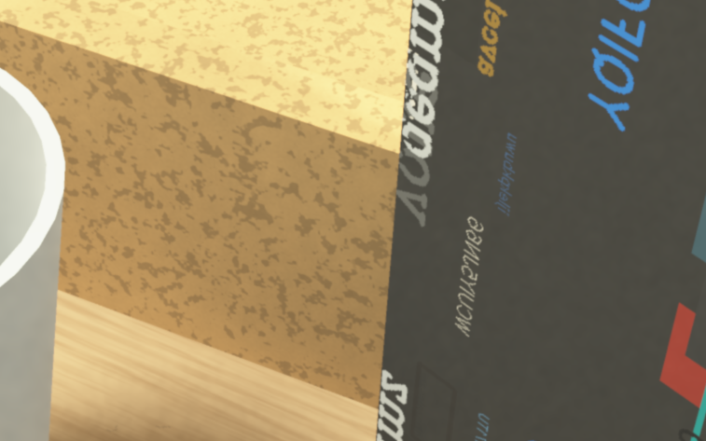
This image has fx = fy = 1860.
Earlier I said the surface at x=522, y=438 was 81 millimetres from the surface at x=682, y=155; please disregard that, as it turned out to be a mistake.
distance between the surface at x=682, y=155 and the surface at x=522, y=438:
77 millimetres
